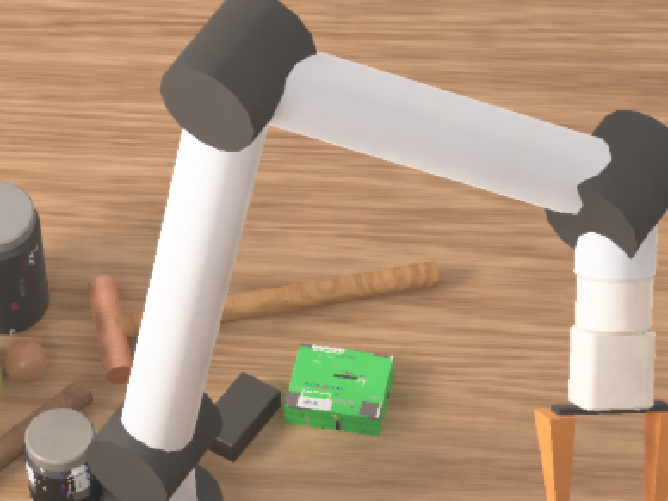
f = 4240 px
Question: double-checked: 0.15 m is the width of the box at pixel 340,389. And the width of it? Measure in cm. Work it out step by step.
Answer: True span = 15.0 cm (given)
No estimate is needed, so the answer is 15.0 cm.
